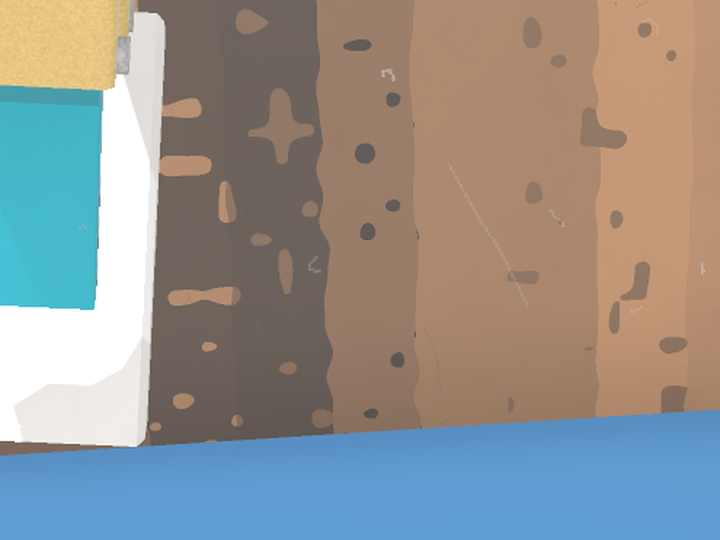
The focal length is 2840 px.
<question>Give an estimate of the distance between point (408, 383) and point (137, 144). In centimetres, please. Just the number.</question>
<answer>50.9</answer>
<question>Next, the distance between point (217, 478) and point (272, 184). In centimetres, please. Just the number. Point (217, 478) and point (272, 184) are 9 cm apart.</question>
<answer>9</answer>
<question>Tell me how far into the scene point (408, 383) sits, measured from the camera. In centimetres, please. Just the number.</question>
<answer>88</answer>
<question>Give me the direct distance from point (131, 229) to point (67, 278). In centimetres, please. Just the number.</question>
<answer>2.1</answer>
